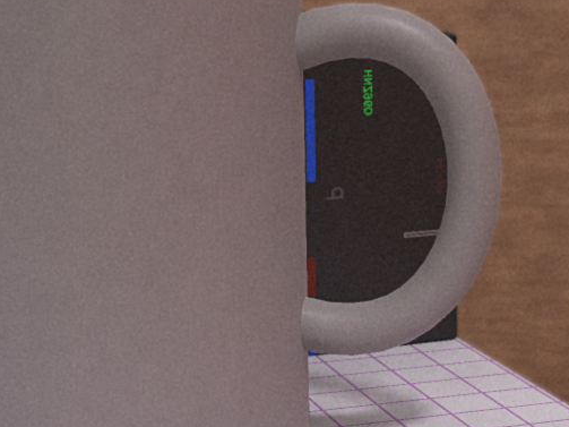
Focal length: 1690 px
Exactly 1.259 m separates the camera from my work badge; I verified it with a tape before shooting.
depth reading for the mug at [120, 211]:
0.281 m
